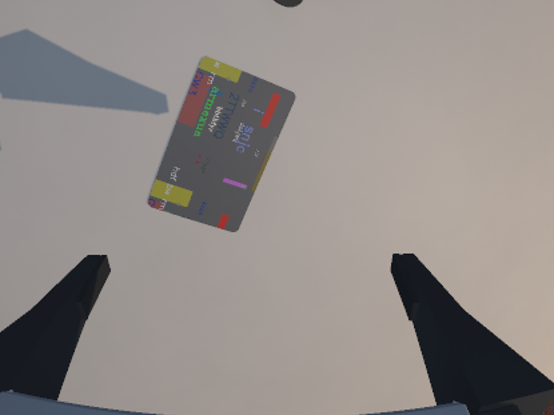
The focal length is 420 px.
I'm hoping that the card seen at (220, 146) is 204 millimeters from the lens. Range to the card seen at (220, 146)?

About 221 millimeters

